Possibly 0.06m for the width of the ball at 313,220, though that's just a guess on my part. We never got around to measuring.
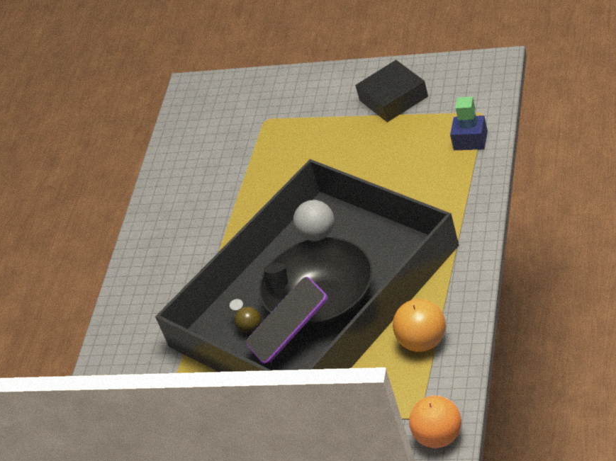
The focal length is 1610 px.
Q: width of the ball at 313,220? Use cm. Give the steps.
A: Depth ≈ 260.1 cm
Opposite edges: (293, 220), (334, 220)
Size in the image = 334 - 293 = 41 px
Real size = depth · size in the image / focal length = 260.1 · 41 / 1610 = 6.6 cm
